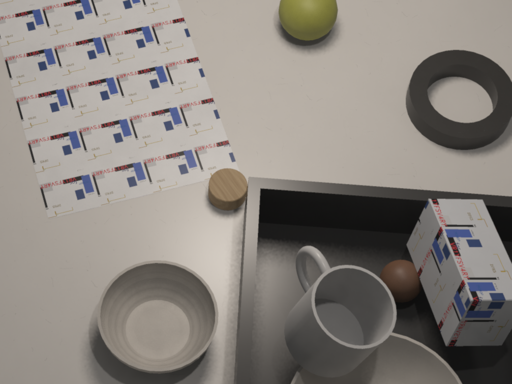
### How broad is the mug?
approx. 0.09 metres

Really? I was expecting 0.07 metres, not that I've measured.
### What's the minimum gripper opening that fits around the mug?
approx. 0.09 metres

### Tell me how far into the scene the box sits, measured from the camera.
approx. 1.23 metres

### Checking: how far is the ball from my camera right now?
approx. 1.31 metres

